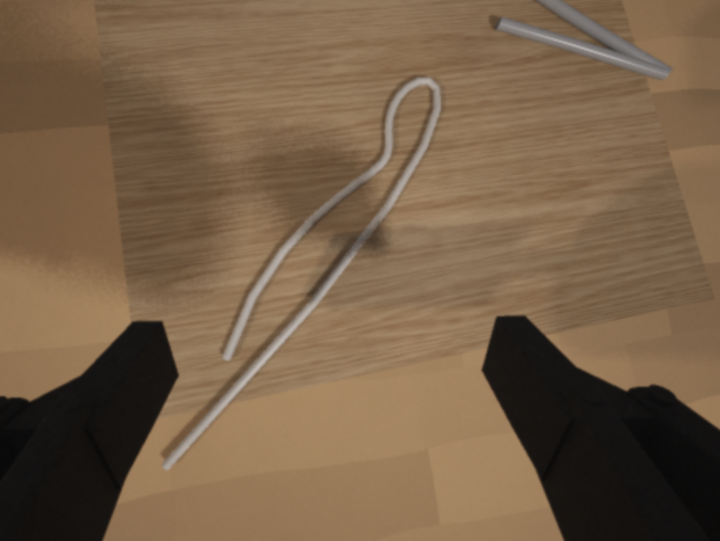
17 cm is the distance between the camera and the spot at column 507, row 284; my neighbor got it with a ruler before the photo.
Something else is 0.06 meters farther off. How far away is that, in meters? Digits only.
0.23
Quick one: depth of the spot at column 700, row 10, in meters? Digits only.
0.209
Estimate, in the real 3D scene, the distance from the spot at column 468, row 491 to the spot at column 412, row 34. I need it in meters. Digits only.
0.223
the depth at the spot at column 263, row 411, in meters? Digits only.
0.145
